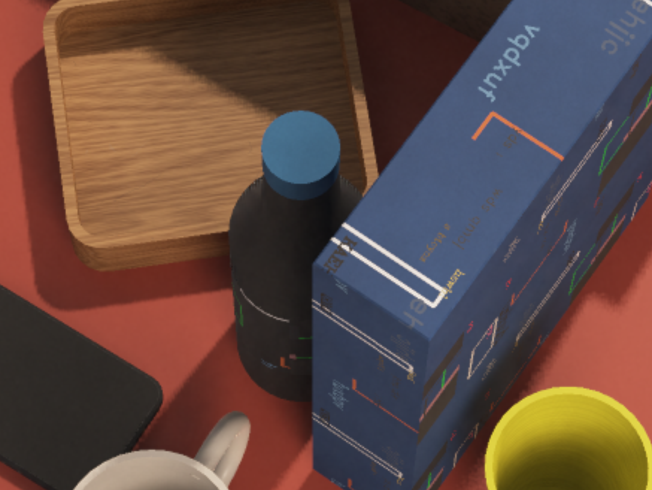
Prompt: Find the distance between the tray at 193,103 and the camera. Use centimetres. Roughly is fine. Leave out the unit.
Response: 136

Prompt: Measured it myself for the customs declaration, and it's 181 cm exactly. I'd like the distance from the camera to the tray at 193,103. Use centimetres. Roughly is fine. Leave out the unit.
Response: 181

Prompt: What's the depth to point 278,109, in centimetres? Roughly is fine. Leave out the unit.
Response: 181

